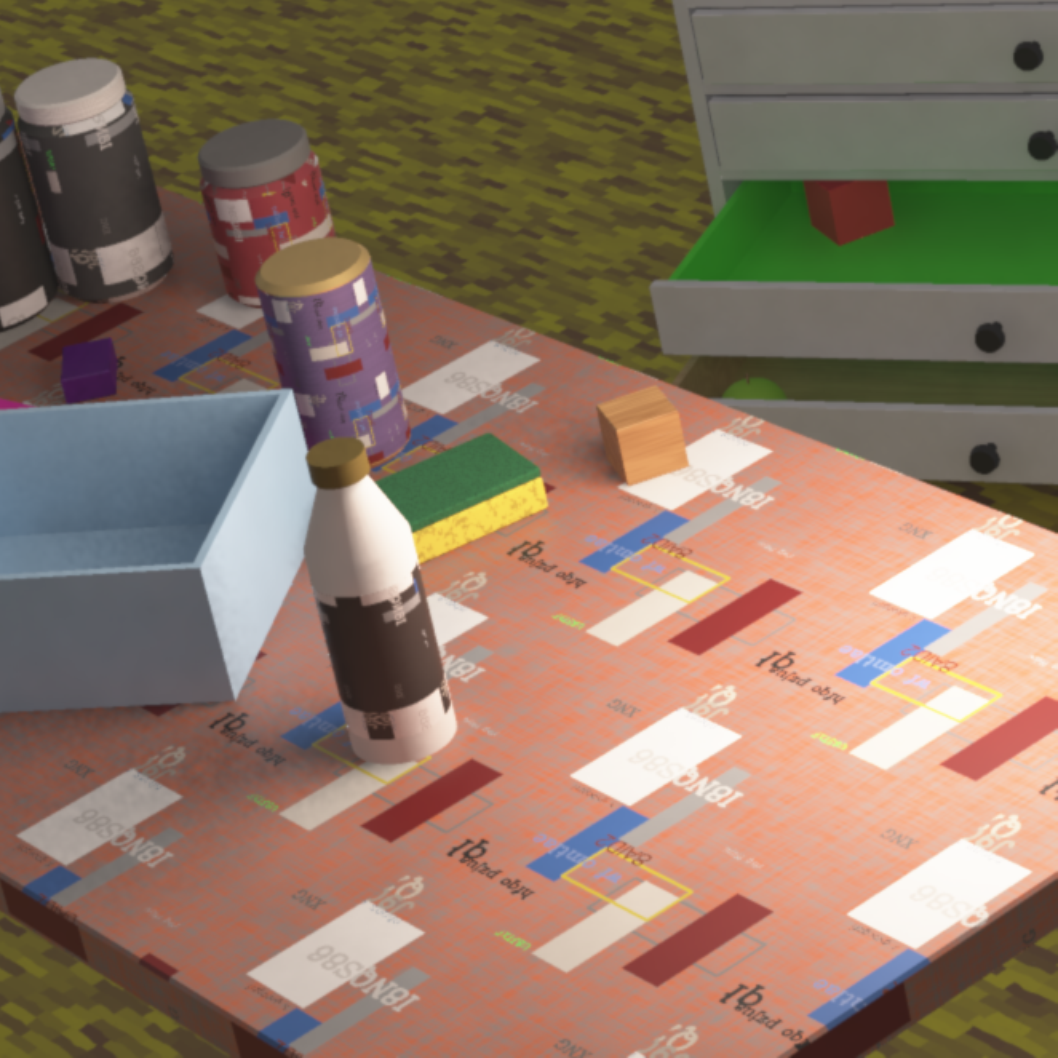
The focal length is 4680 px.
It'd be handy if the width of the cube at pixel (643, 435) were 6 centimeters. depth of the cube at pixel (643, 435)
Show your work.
Real size ≈ 4.3 cm
Endpoints: (605, 448), (679, 423)
Size in pixels = √((679 − 605)² + (448 − 423)²) = 78 px
Depth = focal length × real size ÷ size in pixels = 4680 × 4.3 ÷ 78 = 258.0 cm
